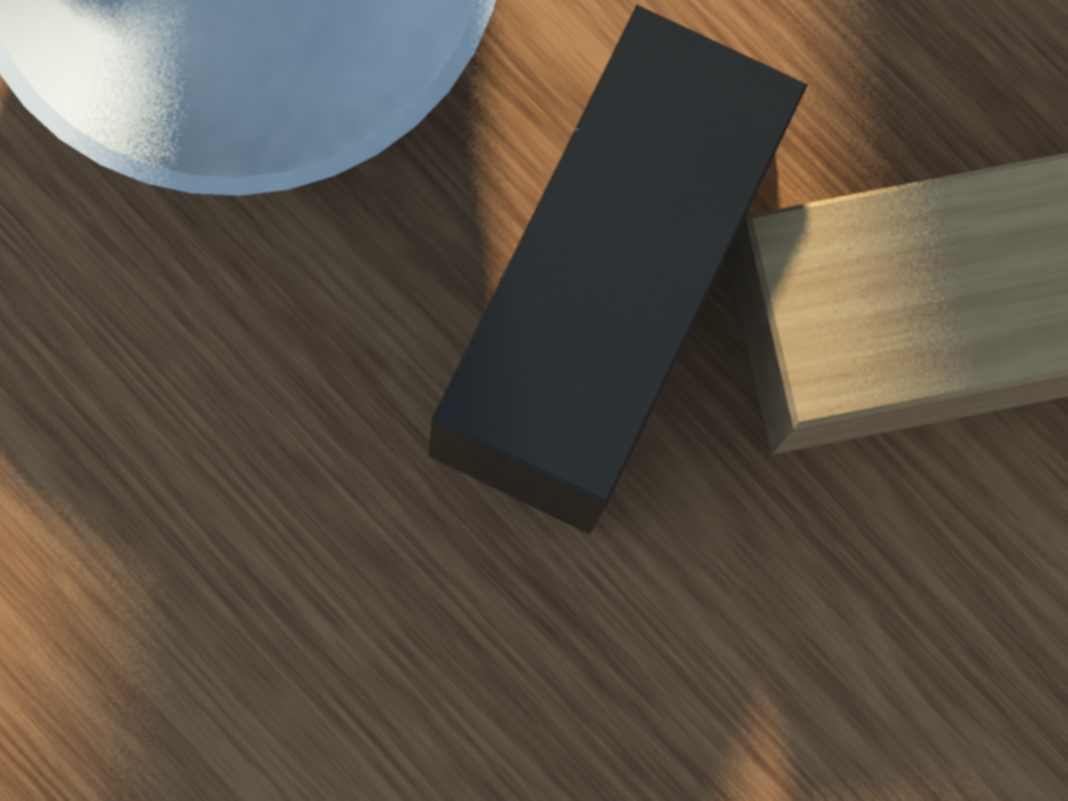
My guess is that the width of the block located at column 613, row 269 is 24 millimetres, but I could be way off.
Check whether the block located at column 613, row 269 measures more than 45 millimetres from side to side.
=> no
